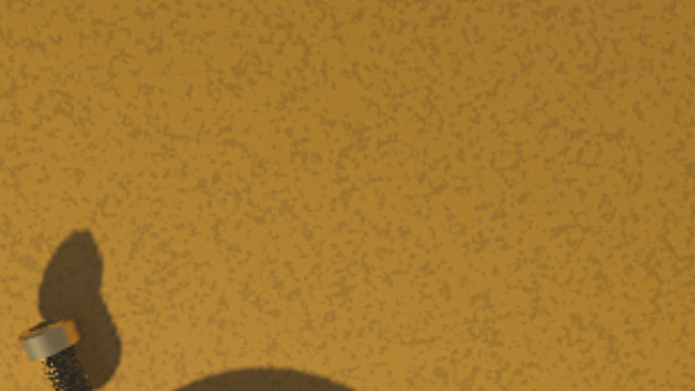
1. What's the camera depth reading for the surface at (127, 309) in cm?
The camera is 42.7 cm from the surface at (127, 309).
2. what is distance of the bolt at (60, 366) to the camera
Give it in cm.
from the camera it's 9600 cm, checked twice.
9600 cm can't be right. It looks like about 41.4 cm.
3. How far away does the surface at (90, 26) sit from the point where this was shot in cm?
40.7 cm or so.
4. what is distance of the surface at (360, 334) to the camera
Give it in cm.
The camera is 42.7 cm from the surface at (360, 334).
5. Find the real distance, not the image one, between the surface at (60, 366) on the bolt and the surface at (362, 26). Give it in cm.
It's about 19.5 cm.
